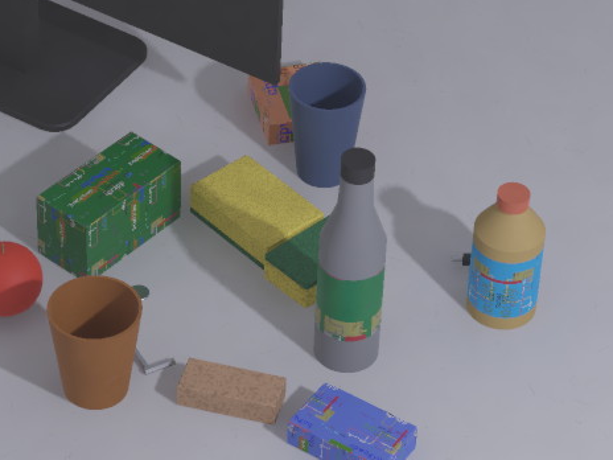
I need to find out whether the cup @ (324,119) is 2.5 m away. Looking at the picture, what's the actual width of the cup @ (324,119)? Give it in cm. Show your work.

Distance from the camera ≈ 265.9 cm
Opposite edges: (292, 124), (358, 124)
Size in the image = 358 − 292 = 66 px
Focal length ≈ 2770 px
True size = distance from the camera × size in the image / focal length = 265.9 × 66 / 2770 = 6.3 cm
